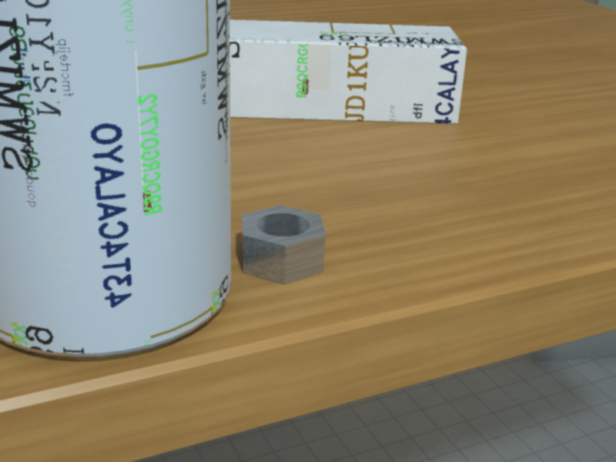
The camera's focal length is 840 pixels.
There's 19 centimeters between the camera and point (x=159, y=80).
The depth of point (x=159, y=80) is 19 centimeters.
